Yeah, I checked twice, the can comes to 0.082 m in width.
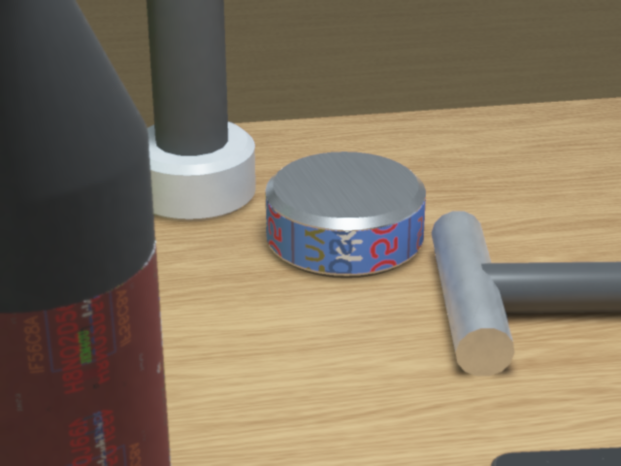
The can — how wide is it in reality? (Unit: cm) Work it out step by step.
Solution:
True span = 8.2 cm (as stated)
So the width is 8.2 cm.
